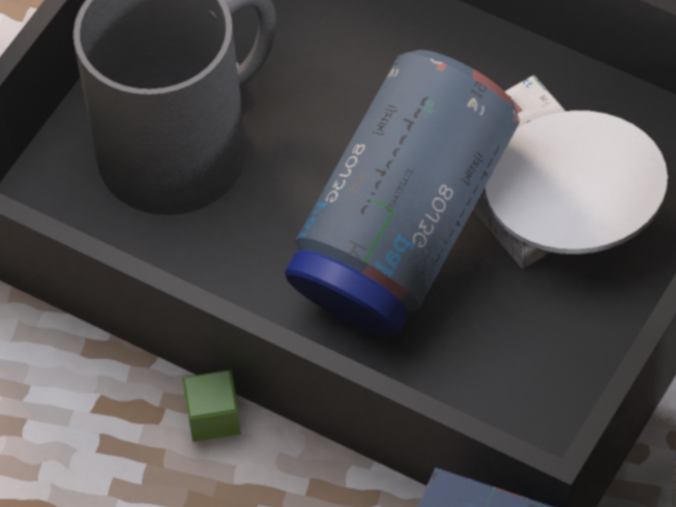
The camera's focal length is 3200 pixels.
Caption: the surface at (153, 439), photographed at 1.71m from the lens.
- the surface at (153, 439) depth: 1.71m
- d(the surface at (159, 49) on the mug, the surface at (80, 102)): 0.07m
